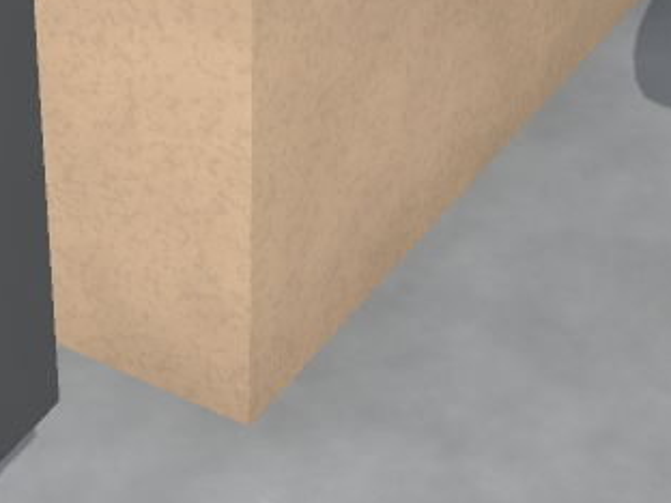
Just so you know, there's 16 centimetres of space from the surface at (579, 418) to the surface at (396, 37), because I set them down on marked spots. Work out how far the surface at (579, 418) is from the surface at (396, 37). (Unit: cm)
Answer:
16 centimetres
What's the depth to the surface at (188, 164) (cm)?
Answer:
Approximately 75.2 centimetres
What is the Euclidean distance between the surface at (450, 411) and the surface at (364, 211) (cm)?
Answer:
Approximately 8.5 centimetres
